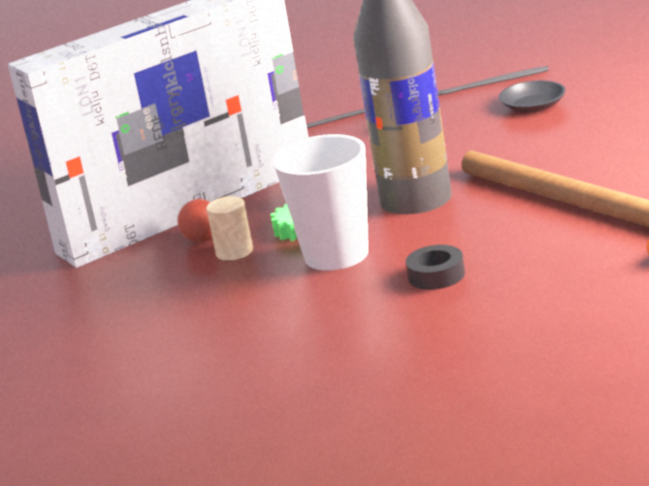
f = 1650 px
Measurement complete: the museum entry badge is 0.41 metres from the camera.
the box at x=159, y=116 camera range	1.7 metres.
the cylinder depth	1.64 metres.
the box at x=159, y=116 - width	0.2 metres.
